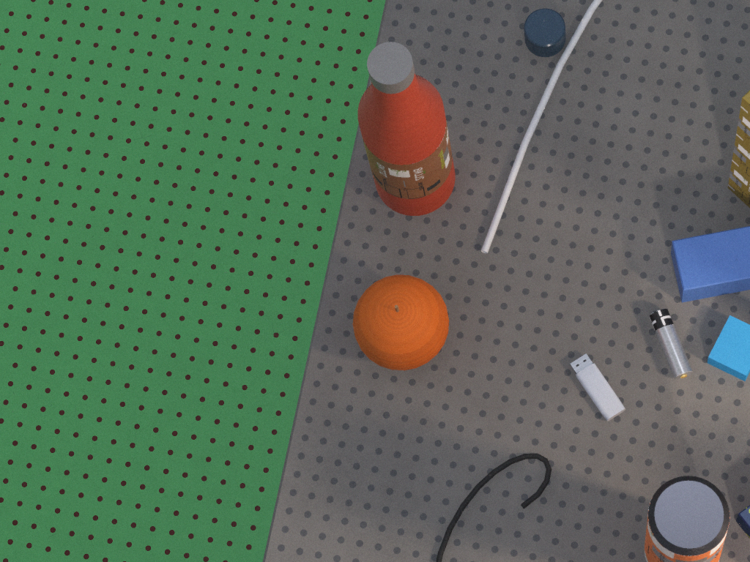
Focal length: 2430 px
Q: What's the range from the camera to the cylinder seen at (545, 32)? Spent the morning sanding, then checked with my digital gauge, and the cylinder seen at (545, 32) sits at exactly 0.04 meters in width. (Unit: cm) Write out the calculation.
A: True size = 4.0 cm (from the question)
Opposite edges: (524, 32), (565, 32)
Size in the image = 565 - 524 = 41 px
Depth = focal length * true size / size in the image = 2430 * 4.0 / 41 = 237.1 cm
